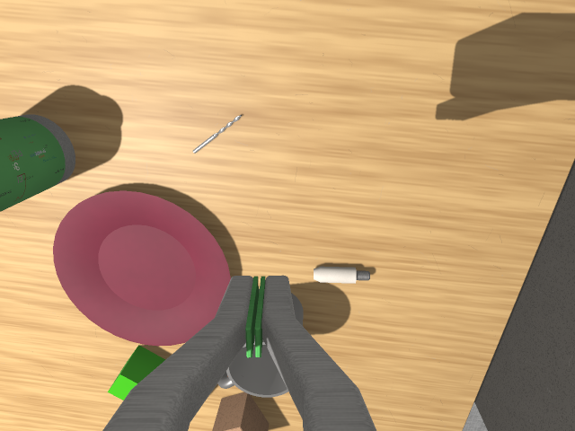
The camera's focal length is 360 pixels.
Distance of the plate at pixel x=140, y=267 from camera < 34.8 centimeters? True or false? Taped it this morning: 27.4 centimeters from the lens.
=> True
